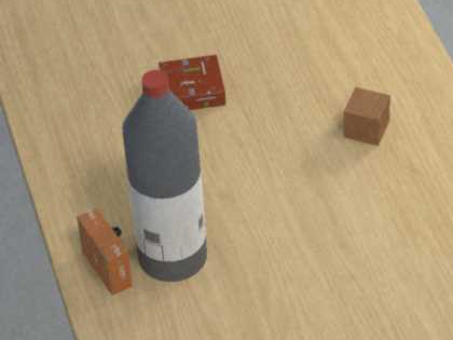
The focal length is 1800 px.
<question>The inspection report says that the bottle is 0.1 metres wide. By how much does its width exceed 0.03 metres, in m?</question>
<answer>Going by the figure you gave, it's 0.07 metres.</answer>
